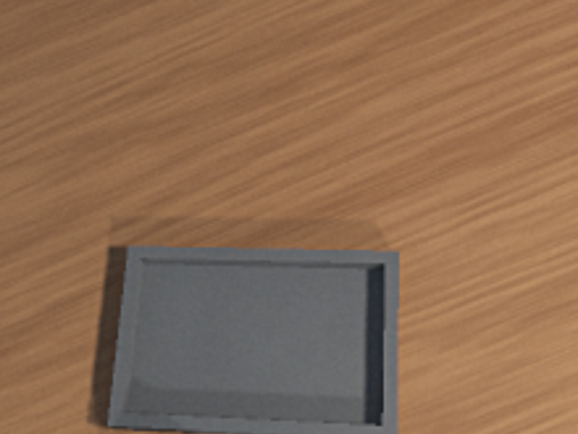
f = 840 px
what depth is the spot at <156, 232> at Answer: 0.435 meters
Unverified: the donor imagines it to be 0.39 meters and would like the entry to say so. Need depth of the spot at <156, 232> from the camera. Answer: 0.435 meters
